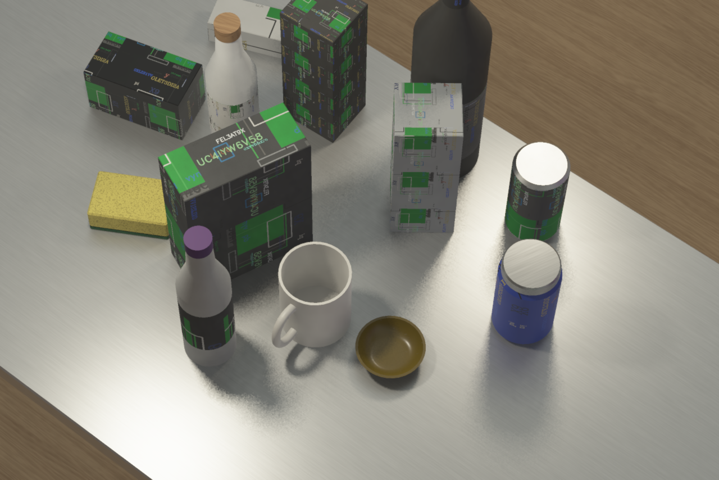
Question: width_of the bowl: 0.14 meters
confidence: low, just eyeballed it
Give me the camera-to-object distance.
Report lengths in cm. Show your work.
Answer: Real size ≈ 7.9 cm
Endpoints: (355, 347), (425, 347)
Size in the image = 425 - 355 = 70 px
Focal length ≈ 1920 px
Depth = focal length * real size / size in the image = 1920 * 7.9 / 70 = 216.7 cm
